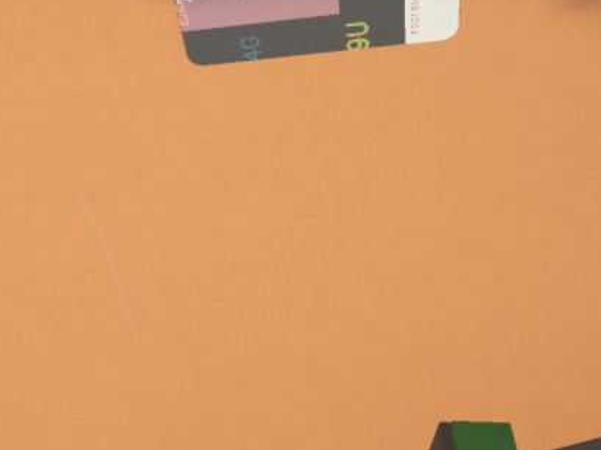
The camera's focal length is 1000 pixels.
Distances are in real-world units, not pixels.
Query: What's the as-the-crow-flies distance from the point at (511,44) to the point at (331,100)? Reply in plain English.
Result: Close to 0.038 m.
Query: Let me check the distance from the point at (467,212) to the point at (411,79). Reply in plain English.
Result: It's about 0.044 m.
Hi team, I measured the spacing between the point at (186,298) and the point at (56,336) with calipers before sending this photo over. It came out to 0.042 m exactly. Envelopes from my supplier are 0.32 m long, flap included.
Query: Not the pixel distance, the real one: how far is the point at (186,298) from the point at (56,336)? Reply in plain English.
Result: I get 0.042 m.
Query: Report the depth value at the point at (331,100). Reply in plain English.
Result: The depth is 0.215 m.
